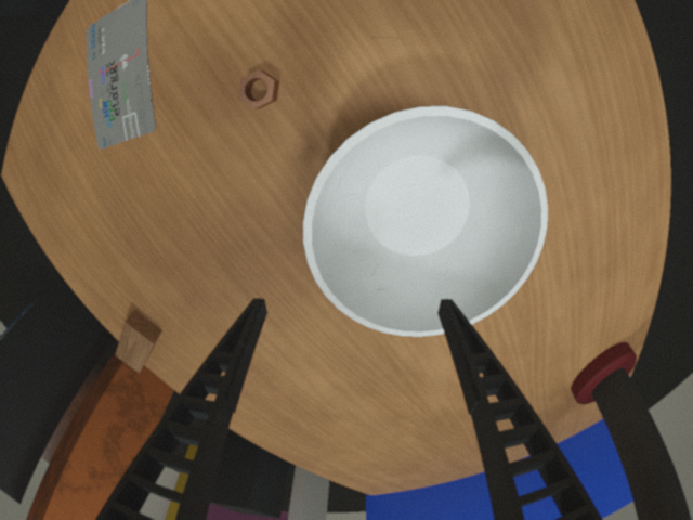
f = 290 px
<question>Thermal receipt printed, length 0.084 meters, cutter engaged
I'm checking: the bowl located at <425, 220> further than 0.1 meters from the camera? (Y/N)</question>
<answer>Y</answer>
